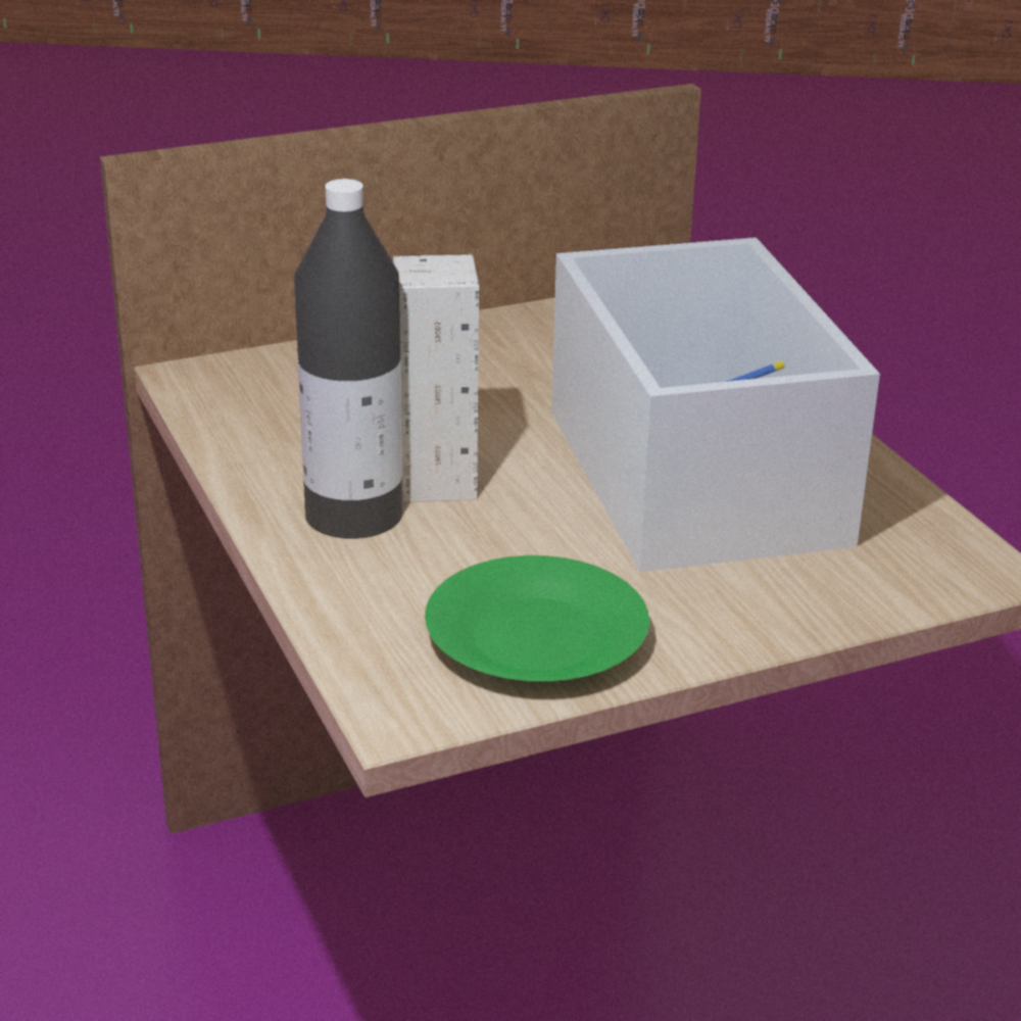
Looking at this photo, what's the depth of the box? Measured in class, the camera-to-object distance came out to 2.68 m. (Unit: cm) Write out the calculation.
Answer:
Distance from the camera ≈ 268.0 cm (as stated)
No estimate is needed, so the answer is 268.0 cm.
